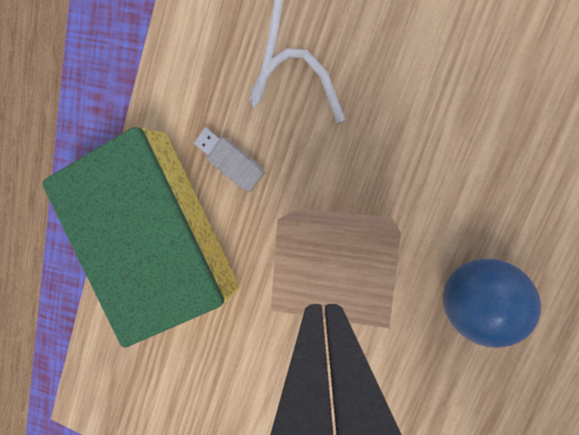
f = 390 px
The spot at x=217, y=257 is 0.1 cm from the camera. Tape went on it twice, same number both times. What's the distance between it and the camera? Roughly 22.4 cm. The 0.1 cm figure must have the wrong number or unit.
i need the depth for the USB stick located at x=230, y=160 I'd estimate 22.1 cm.
